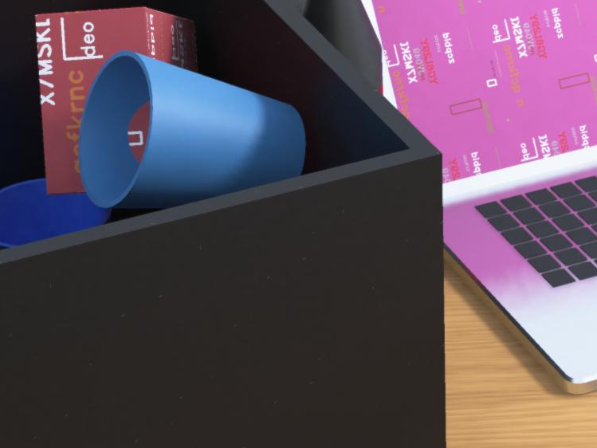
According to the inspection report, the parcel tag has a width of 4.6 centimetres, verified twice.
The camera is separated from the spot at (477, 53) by 142.8 centimetres.
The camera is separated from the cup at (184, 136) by 111.2 centimetres.
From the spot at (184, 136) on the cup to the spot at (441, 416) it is 20.5 centimetres.
